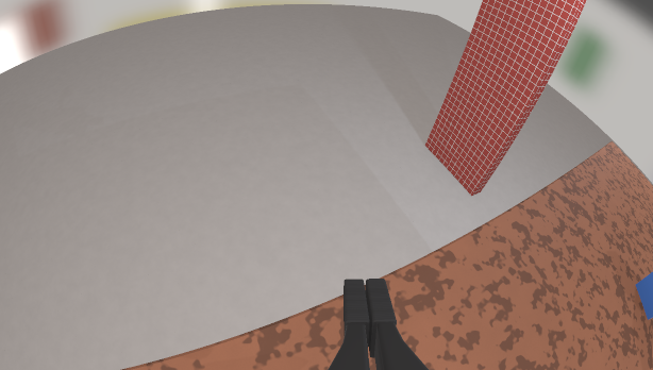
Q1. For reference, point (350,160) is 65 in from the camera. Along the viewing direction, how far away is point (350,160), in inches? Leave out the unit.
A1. 65

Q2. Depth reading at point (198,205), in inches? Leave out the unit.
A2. 51.4

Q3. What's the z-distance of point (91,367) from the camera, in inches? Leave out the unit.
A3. 28.4

